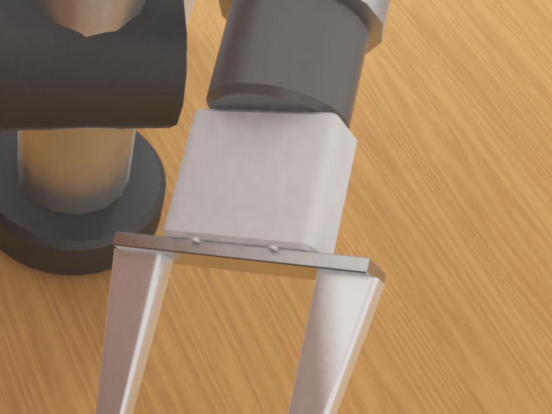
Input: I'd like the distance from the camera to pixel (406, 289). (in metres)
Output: 0.673 m
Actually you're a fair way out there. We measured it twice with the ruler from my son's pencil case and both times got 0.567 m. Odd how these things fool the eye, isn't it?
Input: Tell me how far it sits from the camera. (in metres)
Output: 0.567 m
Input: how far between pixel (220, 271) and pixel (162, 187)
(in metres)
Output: 0.057 m
